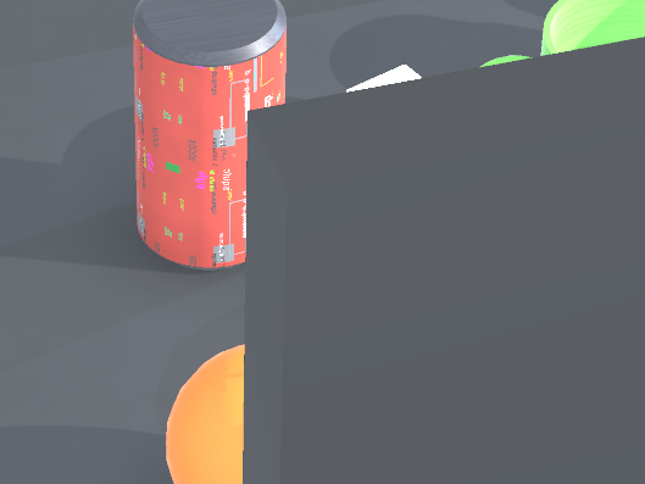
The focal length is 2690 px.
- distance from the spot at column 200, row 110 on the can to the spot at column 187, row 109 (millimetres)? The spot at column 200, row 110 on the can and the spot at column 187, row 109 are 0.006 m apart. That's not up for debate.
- 6 mm
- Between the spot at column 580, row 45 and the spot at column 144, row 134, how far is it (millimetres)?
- 210 mm
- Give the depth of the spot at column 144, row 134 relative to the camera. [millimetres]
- 1201 mm
